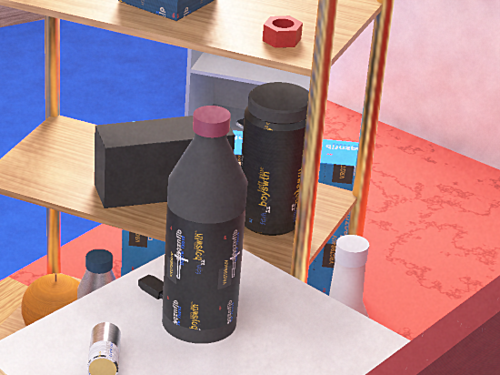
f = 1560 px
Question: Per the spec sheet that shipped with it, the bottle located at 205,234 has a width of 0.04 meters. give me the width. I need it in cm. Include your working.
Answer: Actual size = 4.0 cm (from the question)
There's nothing to calculate: the width is 4.0 cm.
